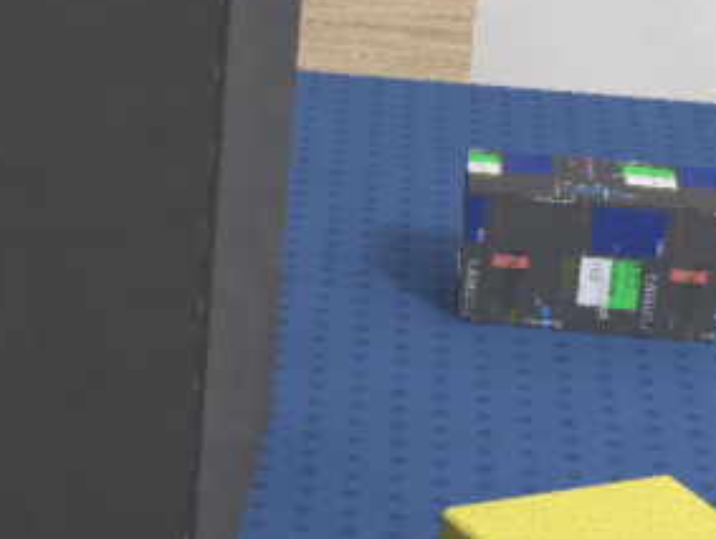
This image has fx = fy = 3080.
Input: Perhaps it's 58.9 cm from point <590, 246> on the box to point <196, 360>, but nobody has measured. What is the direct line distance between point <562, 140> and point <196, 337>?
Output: about 81.5 cm
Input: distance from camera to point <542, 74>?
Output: about 343.1 cm
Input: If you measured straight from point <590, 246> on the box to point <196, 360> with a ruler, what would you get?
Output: about 50.4 cm
